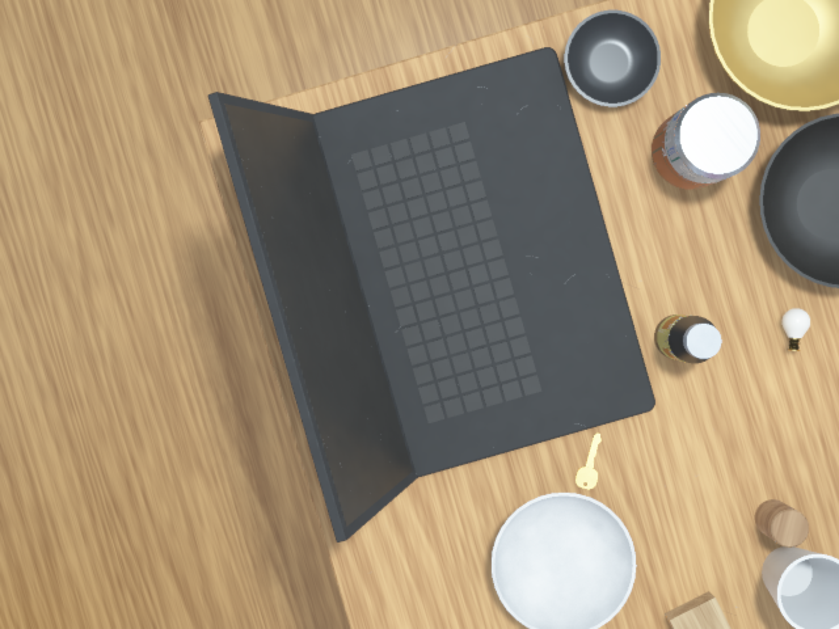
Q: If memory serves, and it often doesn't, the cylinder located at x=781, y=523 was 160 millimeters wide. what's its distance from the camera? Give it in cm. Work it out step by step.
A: Actual span ≈ 3.3 cm
Opposite edges: (772, 537), (792, 507)
Apparent span = sqrt((792 - 772)^2 + (537 - 507)^2) = 36 px
Focal length ≈ 1190 px
Distance from the camera = focal length * actual span / apparent span = 1190 * 3.3 / 36 = 109.1 cm
